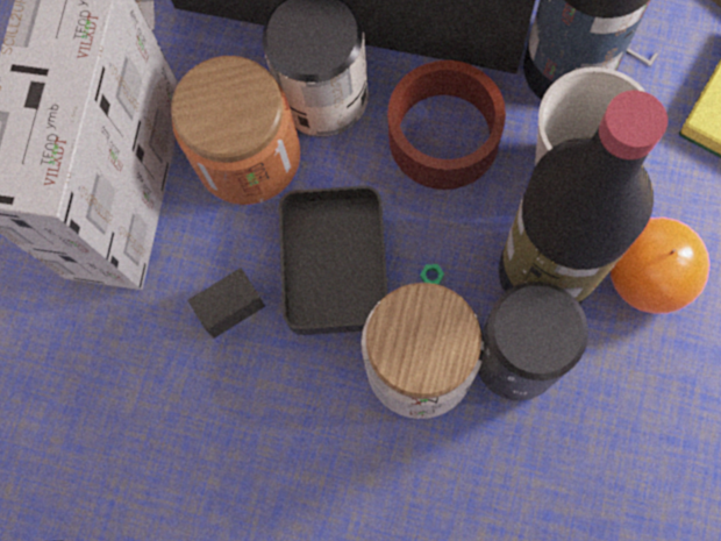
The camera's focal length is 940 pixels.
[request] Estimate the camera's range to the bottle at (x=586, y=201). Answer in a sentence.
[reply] The camera is 20.6 inches from the bottle at (x=586, y=201).
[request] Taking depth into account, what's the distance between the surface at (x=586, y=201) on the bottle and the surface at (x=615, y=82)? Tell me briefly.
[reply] ~7.3 inches
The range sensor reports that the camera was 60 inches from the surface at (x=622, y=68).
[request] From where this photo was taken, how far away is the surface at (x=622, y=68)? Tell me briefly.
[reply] According to the information above, 60 inches.
